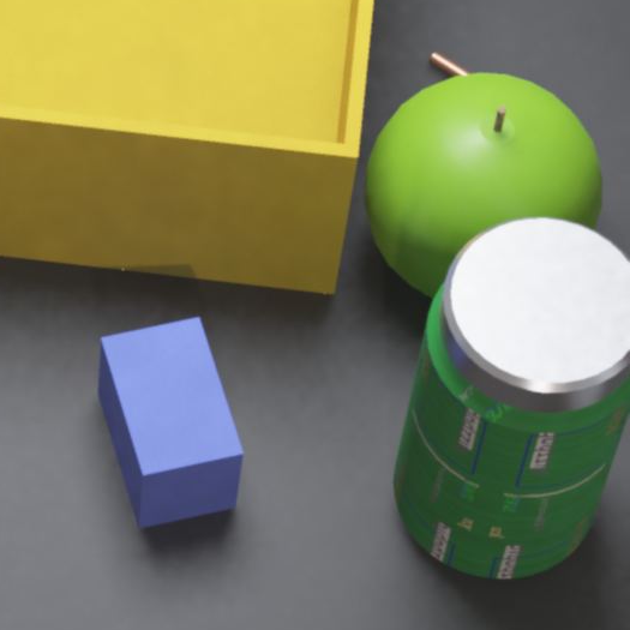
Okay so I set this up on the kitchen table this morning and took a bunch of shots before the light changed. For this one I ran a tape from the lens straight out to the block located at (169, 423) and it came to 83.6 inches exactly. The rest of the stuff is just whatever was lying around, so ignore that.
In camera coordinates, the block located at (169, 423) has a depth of 83.6 inches.
